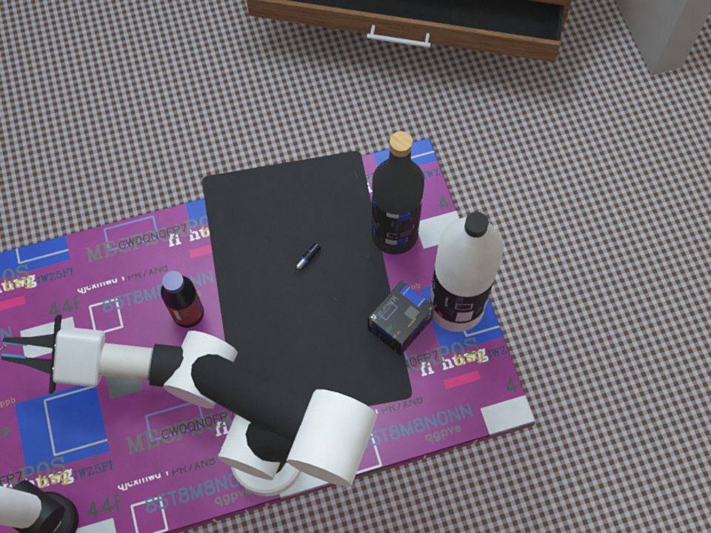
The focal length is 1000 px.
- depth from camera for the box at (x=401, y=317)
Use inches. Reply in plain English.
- The camera is 59.3 inches from the box at (x=401, y=317).
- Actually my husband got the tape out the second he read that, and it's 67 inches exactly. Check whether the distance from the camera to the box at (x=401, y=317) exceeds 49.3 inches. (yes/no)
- Yes.
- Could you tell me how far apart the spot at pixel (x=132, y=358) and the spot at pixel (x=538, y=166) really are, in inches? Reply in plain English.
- Straight line: 61.1 inches.
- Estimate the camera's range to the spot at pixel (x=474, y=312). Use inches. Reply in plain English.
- The depth is 66.3 inches.
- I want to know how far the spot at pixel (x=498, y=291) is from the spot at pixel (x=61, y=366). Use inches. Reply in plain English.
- It comes to 54 inches.
